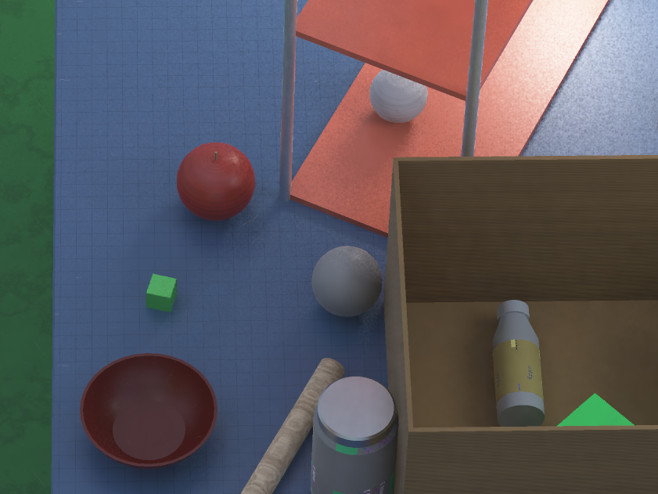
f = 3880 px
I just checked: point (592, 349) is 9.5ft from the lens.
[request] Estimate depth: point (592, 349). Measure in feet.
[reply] Based on your figure, 9.5ft.
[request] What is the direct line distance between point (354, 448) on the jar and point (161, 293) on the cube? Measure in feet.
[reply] I get 0.8ft.
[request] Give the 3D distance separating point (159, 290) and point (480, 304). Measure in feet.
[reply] I get 0.8ft.
